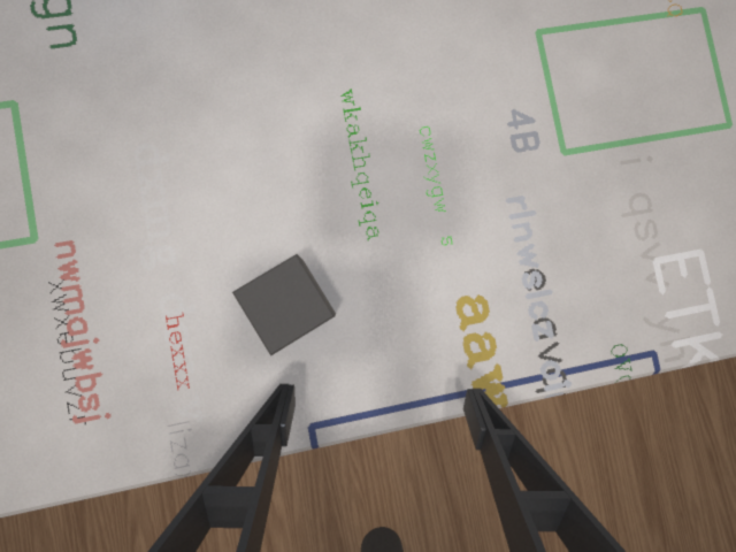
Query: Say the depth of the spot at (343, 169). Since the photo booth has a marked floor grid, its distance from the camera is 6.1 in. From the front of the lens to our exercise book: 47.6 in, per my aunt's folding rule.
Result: 6.1 in
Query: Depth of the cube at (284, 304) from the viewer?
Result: Approximately 5 in
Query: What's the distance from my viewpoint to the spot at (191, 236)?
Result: Approximately 5.9 in
